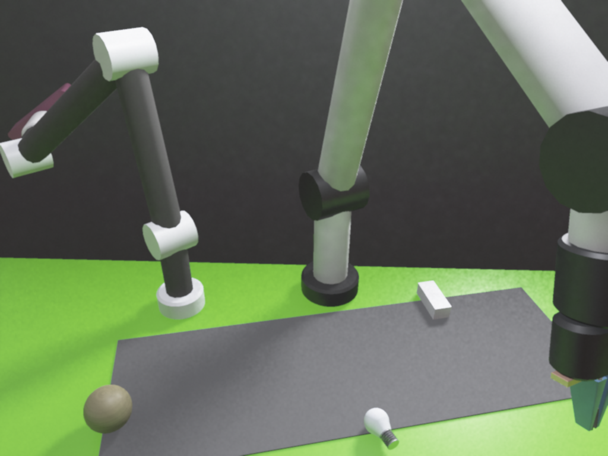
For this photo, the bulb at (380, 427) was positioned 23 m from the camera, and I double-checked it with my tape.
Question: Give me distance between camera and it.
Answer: Roughly 23 inches. The 23 m figure must have the wrong number or unit.

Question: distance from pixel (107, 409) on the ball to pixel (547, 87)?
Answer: 22 inches

